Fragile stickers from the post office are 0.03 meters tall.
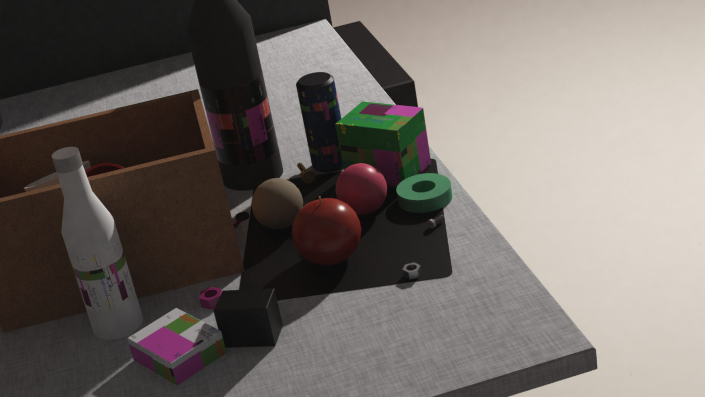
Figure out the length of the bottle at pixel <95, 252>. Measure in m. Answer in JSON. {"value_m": 0.24}
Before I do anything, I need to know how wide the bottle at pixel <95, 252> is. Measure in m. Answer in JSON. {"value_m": 0.06}
